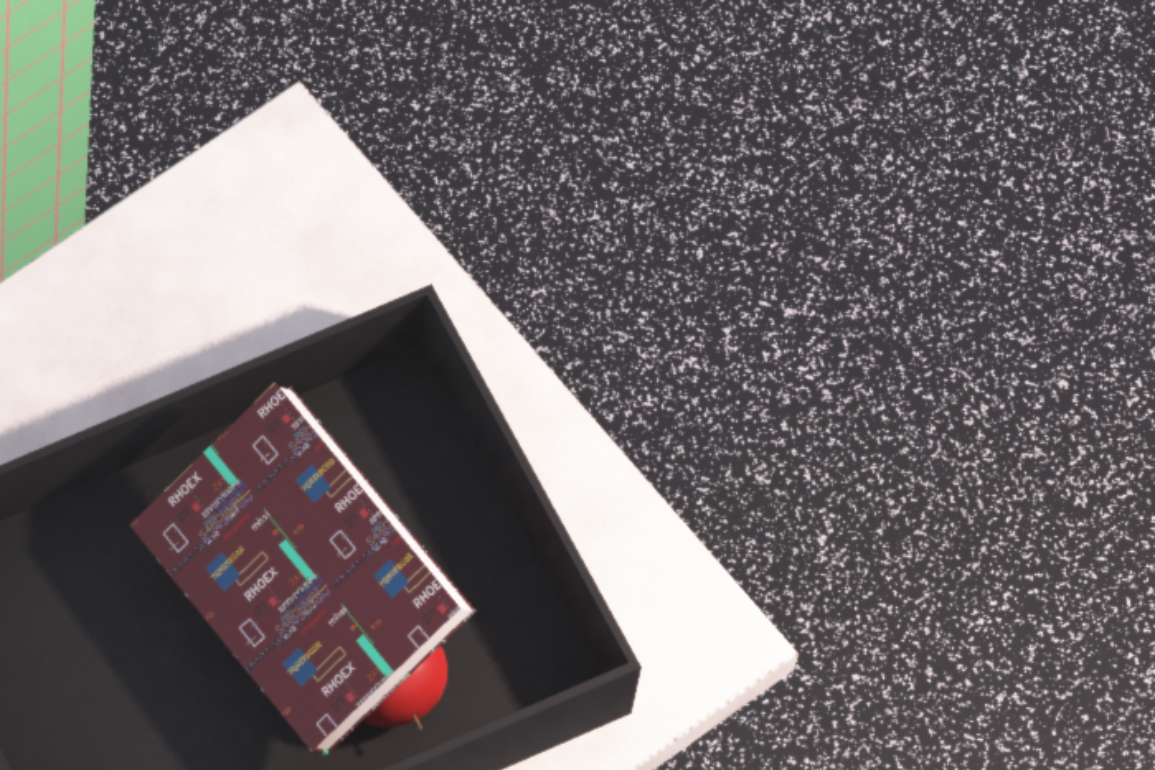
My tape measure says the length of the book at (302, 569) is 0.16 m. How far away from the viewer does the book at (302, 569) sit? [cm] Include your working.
Real size ≈ 16.0 cm, as given
Opposite edges: (204, 451), (397, 685)
Size in pixels = sqrt((397 - 204)^2 + (685 - 451)^2) = 303 px
Focal length ≈ 7670 px
Distance from the camera = focal length * real size / size in pixels = 7670 * 16.0 / 303 = 405.0 cm
